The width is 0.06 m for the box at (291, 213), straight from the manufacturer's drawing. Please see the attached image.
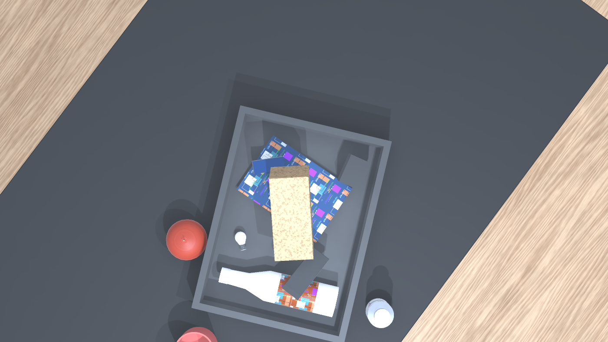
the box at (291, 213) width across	0.06 m.
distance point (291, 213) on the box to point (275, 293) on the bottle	0.15 m.
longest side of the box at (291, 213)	0.14 m.
